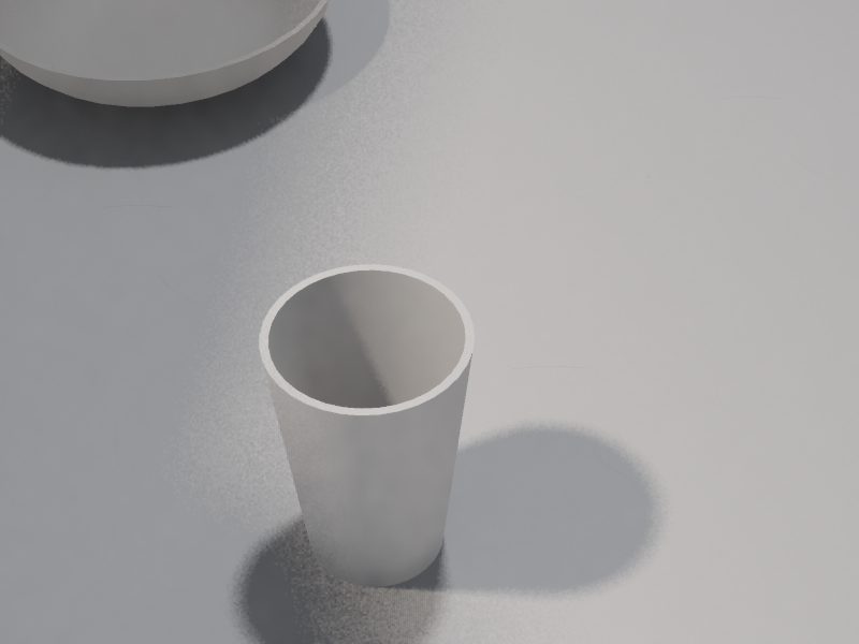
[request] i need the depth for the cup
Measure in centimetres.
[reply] 57.8 centimeters.
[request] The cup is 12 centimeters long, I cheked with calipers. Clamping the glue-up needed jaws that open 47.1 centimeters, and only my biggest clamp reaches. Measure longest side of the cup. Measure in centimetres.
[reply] 12 centimeters.
